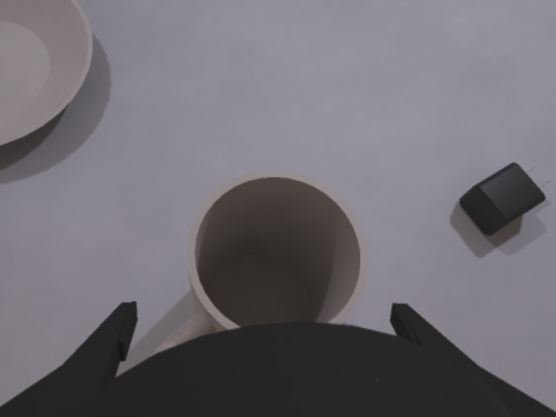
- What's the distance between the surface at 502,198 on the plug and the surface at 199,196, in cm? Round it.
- 18 centimeters
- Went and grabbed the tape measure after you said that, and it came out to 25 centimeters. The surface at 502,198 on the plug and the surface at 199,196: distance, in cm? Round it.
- 25 centimeters
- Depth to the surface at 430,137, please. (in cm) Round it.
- 49 centimeters
